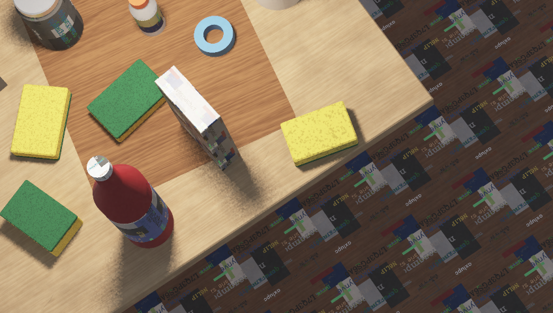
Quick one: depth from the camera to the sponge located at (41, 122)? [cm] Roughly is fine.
about 202 cm

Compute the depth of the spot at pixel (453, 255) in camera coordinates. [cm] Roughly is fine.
about 281 cm

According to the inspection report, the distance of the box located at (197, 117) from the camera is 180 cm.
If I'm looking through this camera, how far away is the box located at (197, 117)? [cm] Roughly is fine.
180 cm

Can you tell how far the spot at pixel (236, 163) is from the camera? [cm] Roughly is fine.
about 197 cm

